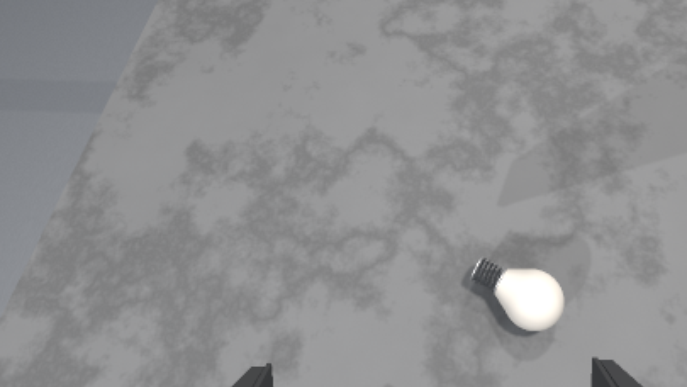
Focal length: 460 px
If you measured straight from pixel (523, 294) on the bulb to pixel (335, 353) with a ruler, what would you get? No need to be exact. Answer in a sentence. The segment joining pixel (523, 294) on the bulb and pixel (335, 353) has a length of 9 centimetres.
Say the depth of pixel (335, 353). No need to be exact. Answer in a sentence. The z-distance from the camera to pixel (335, 353) is 21 centimetres.
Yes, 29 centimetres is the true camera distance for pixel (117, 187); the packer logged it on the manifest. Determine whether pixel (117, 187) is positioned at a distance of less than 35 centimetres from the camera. yes
